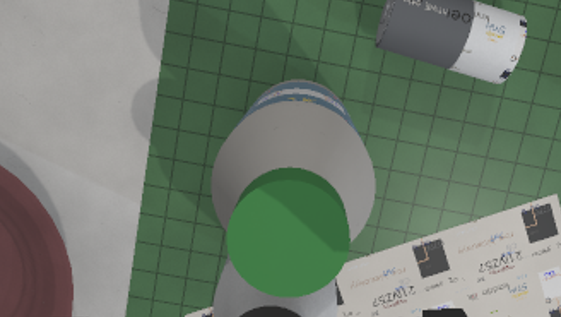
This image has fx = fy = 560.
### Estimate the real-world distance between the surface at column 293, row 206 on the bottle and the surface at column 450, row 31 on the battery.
144 mm

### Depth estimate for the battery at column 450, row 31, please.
239 mm

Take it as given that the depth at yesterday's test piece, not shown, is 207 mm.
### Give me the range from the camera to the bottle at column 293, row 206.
134 mm

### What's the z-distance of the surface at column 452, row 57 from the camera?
246 mm

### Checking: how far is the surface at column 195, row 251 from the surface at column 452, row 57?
164 mm

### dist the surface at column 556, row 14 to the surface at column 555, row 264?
132 mm

